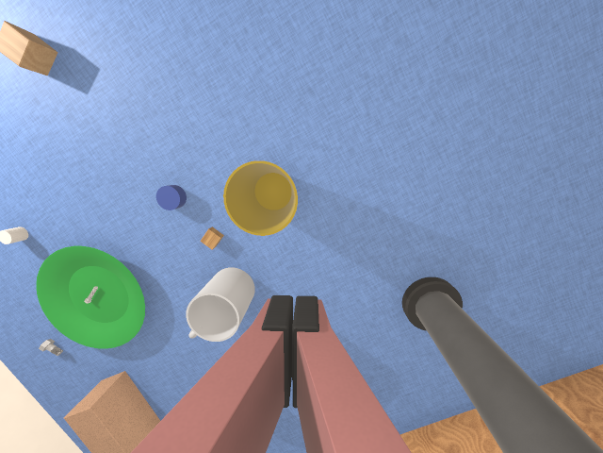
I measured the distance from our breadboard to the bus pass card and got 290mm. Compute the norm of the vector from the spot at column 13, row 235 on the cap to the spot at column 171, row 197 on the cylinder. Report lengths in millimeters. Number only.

288

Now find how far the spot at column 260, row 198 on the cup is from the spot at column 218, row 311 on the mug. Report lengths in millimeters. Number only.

203

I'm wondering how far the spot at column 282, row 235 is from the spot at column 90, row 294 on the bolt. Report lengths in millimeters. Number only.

363

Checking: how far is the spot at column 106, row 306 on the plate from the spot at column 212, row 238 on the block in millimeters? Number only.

255

